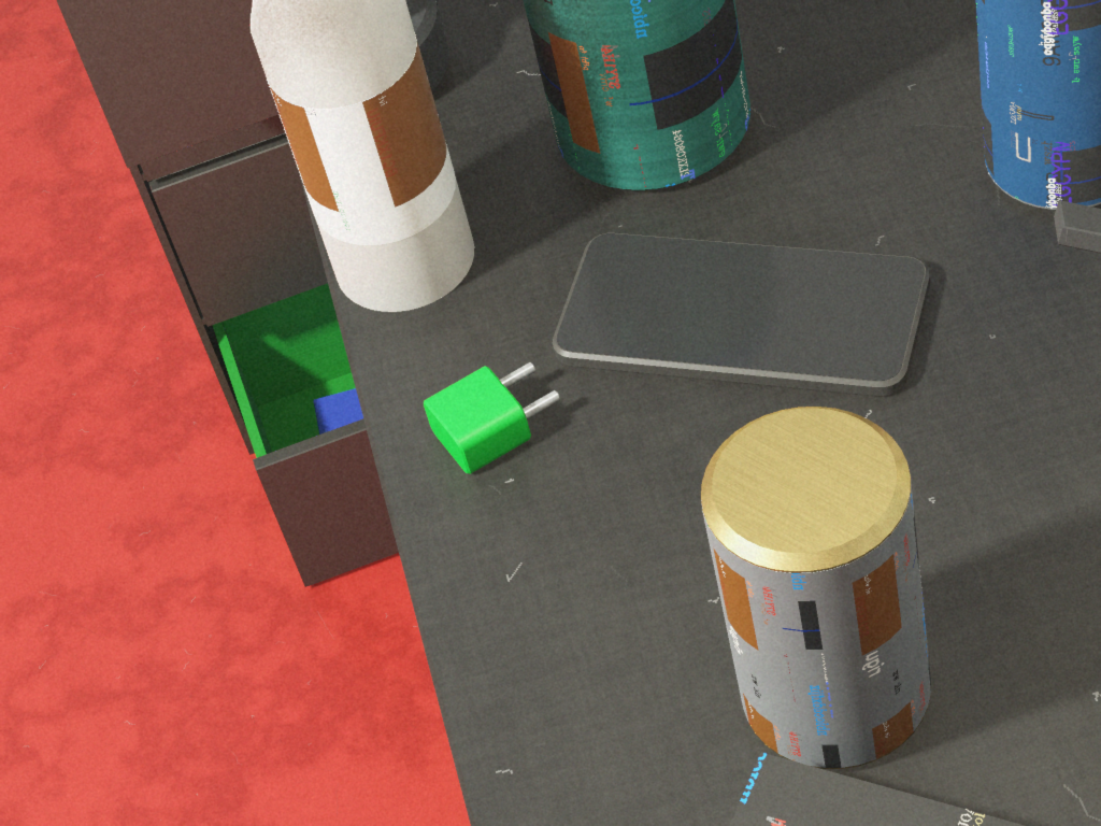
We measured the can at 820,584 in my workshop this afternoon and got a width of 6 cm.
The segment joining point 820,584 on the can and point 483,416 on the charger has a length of 21 cm.
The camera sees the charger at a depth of 88 cm.
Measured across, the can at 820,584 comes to 6 cm.
